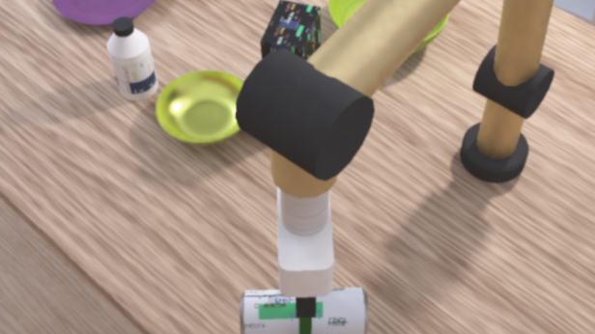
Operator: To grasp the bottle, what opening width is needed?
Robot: 5.7cm.
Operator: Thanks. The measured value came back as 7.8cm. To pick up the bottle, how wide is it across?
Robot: 7.8cm.
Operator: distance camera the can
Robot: 113.4cm.
